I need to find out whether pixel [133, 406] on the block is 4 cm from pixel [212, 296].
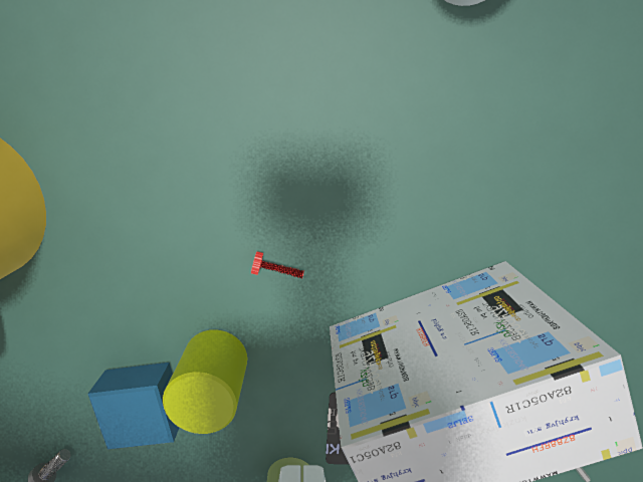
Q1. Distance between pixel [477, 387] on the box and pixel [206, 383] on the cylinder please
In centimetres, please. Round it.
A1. 12 cm.

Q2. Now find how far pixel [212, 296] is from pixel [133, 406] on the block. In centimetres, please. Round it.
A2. 7 cm.

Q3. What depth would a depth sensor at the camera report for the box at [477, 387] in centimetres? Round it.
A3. 16 cm.

